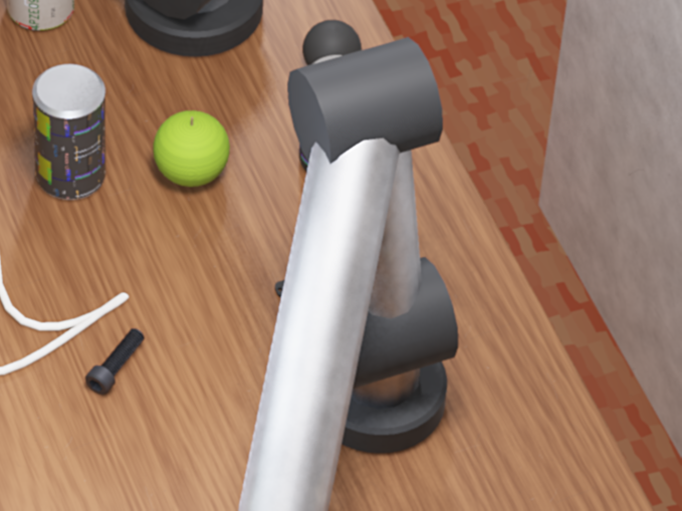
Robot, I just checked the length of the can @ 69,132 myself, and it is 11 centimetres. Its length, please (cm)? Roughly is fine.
11 centimetres

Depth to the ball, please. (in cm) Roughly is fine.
263 centimetres

